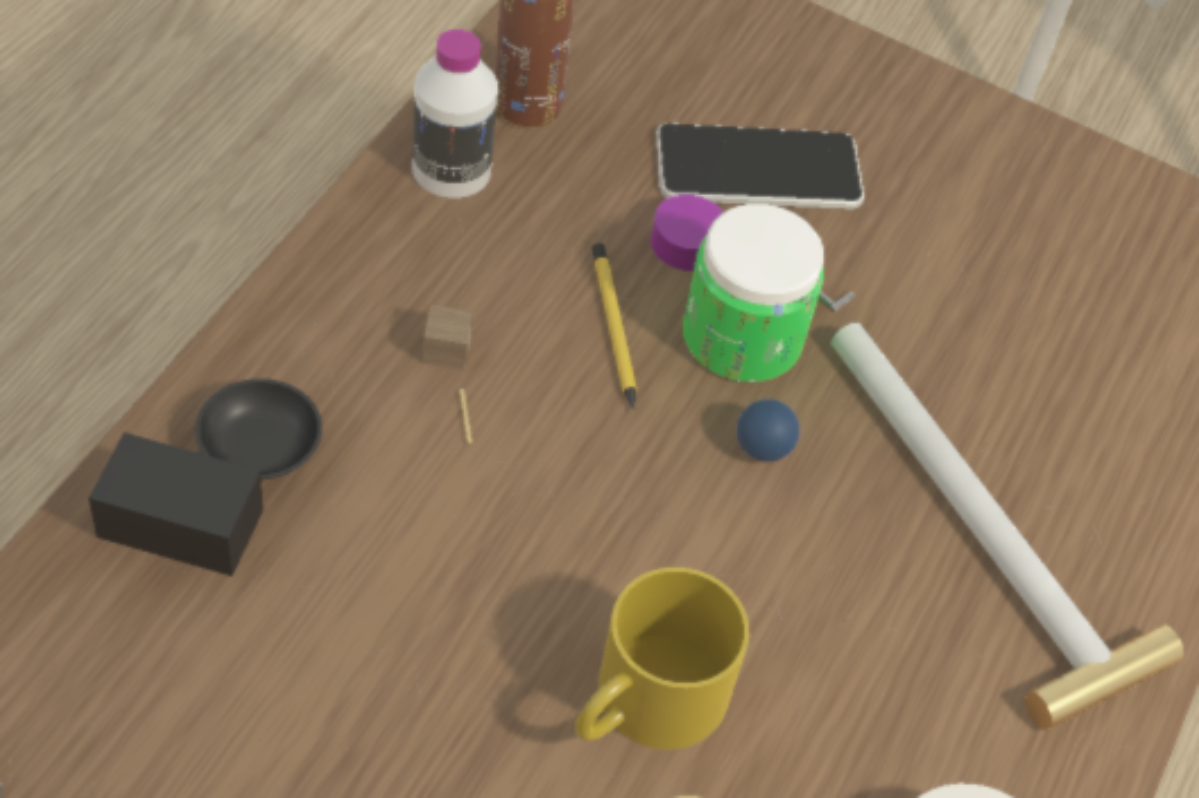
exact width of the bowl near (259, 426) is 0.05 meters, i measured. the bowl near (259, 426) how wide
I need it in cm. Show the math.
Actual span = 5.0 cm (as stated)
There's nothing to calculate: the width is 5.0 cm.
